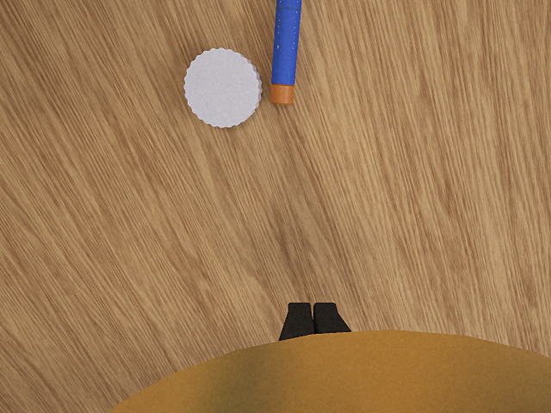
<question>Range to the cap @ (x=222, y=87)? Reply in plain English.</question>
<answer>Measured from the camera, the cap @ (x=222, y=87) is 21.2 cm away.</answer>
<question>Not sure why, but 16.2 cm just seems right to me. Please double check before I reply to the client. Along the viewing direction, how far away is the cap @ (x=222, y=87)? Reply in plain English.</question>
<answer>The cap @ (x=222, y=87) sits 21.2 cm from the camera.</answer>
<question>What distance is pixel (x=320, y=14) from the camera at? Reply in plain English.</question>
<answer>The scene depth at pixel (x=320, y=14) is 21.5 cm.</answer>
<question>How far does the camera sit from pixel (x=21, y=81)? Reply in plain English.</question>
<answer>In camera coordinates, pixel (x=21, y=81) has a depth of 23.7 cm.</answer>
